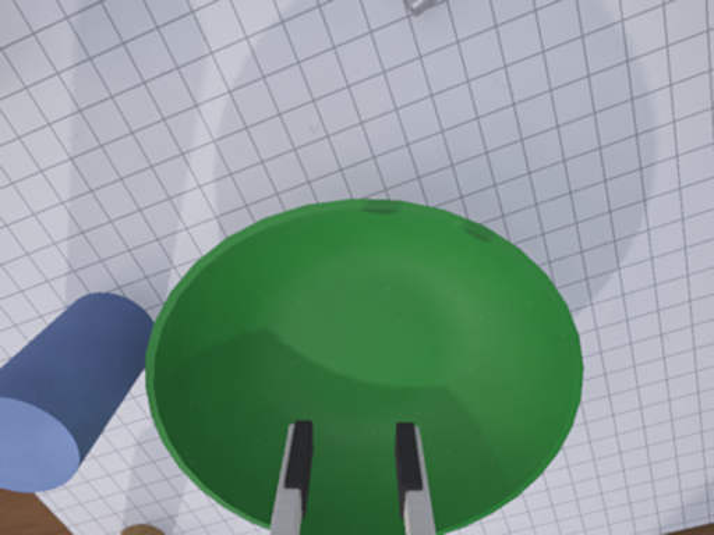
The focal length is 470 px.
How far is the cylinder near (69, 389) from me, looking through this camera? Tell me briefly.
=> About 147 millimeters from the camera.
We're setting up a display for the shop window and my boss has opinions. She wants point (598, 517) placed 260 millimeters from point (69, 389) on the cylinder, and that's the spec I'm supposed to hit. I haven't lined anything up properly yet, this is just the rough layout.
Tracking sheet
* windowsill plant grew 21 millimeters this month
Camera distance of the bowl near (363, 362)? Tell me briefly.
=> Its depth is about 203 millimeters.
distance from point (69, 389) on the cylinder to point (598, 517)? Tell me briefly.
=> About 262 millimeters, straight-line.
